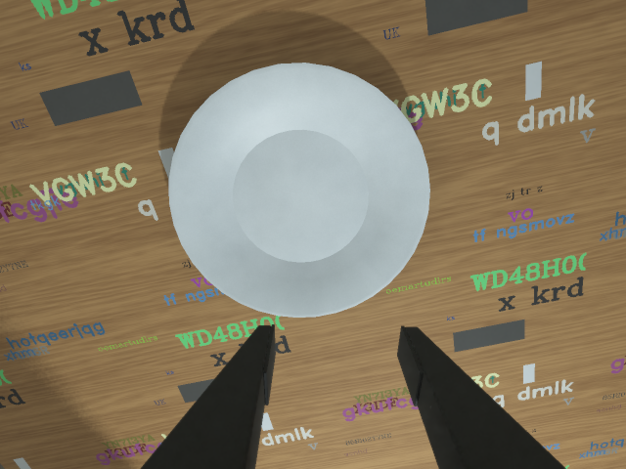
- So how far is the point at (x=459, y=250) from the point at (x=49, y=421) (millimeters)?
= 399
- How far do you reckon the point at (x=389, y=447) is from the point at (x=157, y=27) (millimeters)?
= 401
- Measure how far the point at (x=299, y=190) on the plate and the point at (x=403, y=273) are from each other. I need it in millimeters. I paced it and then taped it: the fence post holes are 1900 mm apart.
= 107
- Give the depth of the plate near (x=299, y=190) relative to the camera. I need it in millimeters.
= 231
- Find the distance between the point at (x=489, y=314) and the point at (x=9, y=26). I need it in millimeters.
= 392
